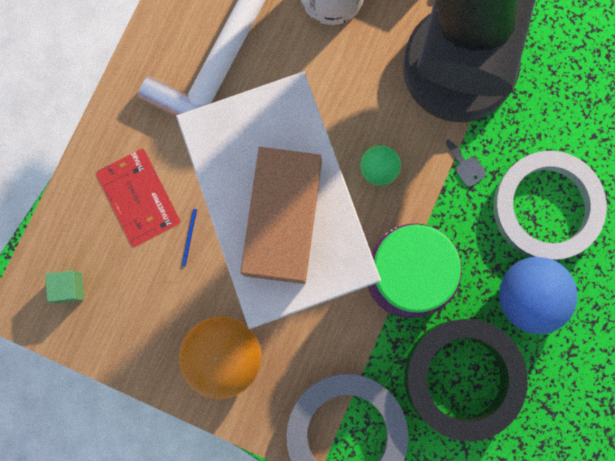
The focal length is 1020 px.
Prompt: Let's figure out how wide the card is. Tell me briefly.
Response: Width-wise, the card comes in at 5.4 centimetres.

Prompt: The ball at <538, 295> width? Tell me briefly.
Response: The ball at <538, 295> measures 7.1 centimetres across.

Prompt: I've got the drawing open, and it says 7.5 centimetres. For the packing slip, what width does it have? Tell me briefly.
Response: The span of the ball at <538, 295> from edge to edge is 7.5 centimetres.

